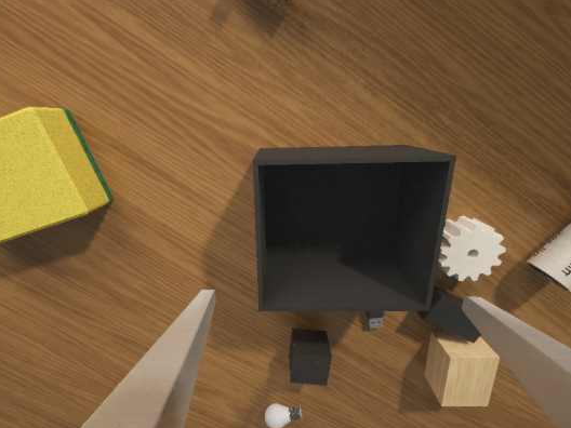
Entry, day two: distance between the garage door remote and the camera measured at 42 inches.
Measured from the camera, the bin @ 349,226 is 9.8 inches away.
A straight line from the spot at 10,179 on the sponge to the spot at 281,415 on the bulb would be 11.8 inches long.
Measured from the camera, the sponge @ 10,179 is 7.7 inches away.
